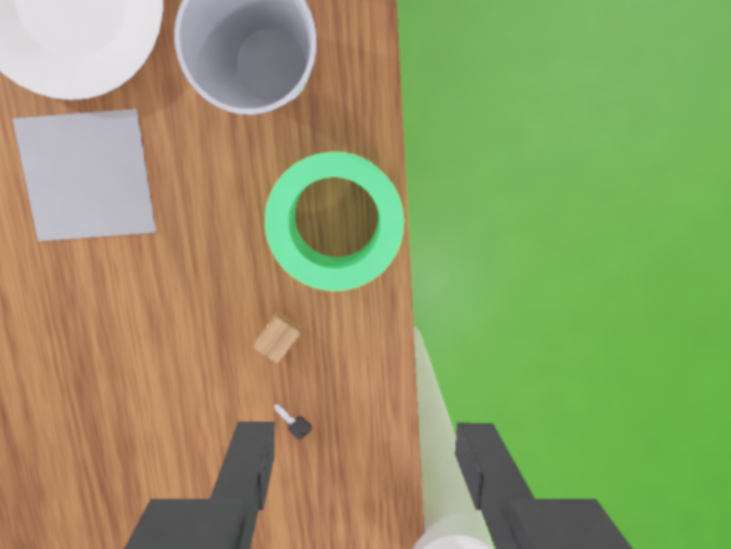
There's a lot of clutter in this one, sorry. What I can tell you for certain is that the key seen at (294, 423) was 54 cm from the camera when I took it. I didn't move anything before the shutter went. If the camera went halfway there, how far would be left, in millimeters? 270mm
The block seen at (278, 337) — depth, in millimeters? 505mm
